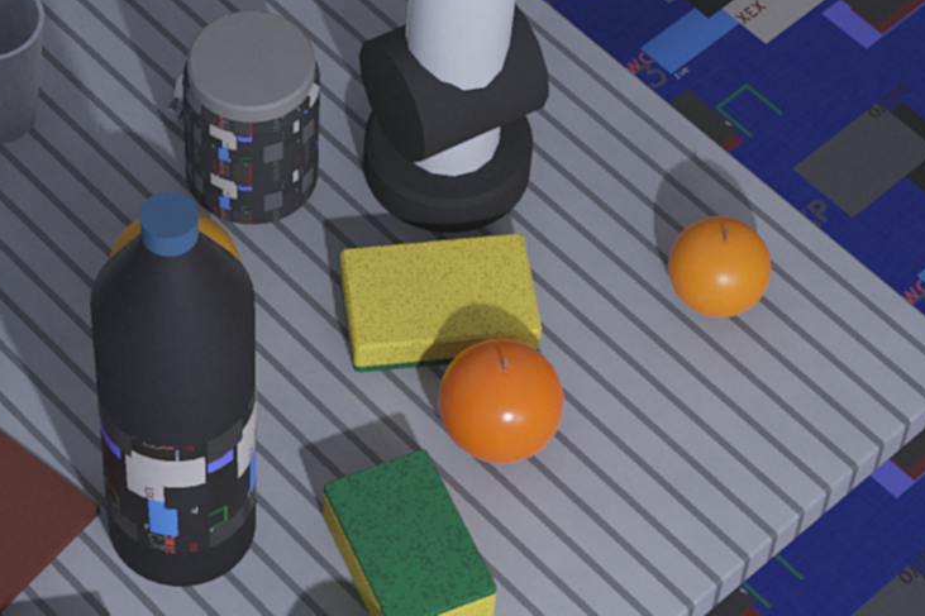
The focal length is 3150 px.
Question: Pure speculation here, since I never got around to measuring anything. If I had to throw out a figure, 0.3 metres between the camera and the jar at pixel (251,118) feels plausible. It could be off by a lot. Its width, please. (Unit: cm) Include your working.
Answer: Depth ~ 192.6 cm
Opposite edges: (184, 118), (319, 118)
Apparent size = 319 - 184 = 135 px
True size = depth * apparent size / focal length = 192.6 * 135 / 3150 = 8.3 cm
